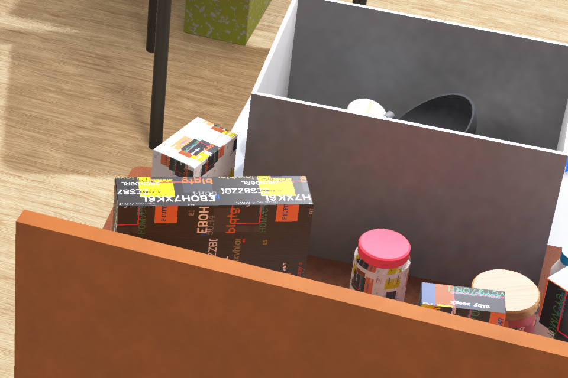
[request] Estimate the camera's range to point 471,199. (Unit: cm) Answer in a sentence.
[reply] It's 213 centimetres away.
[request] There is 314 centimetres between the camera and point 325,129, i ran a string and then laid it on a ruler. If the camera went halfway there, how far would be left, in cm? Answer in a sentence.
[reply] It works out to 157 centimetres.
